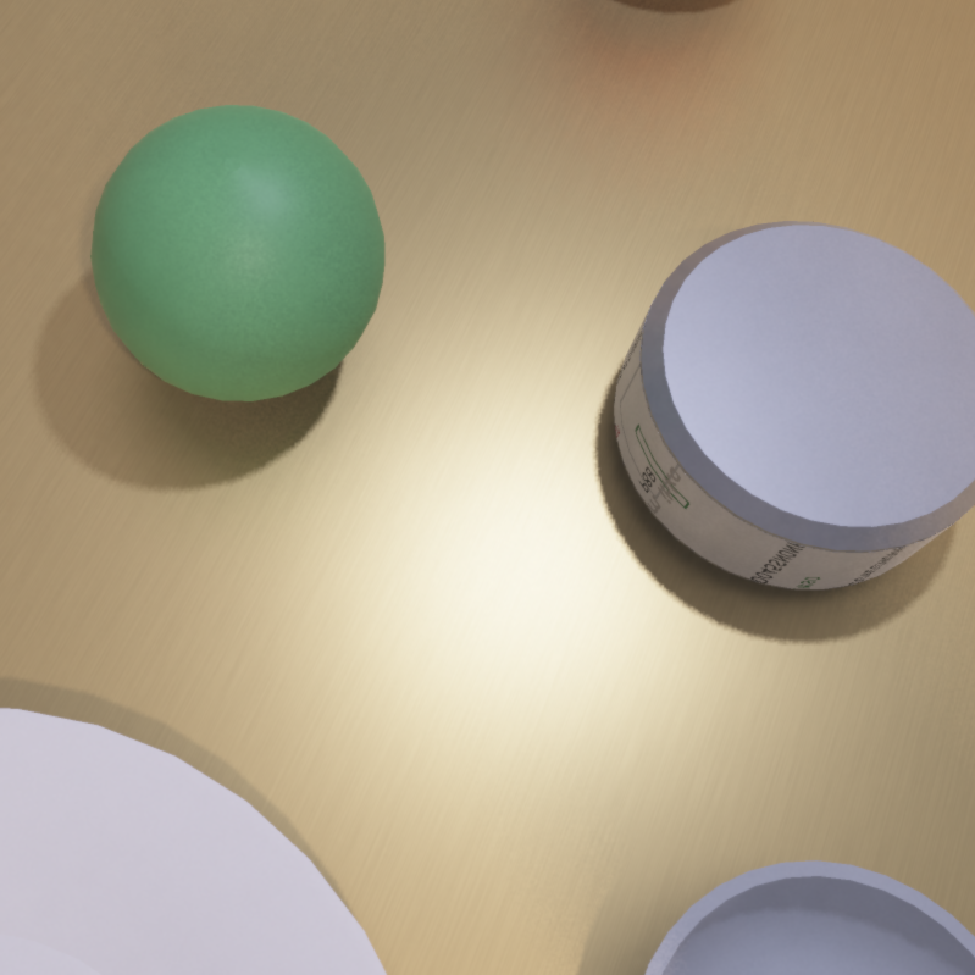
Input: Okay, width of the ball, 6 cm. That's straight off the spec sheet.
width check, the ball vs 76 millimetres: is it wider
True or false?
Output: false
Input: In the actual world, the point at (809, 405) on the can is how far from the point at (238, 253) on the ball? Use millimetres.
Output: roughly 123 millimetres
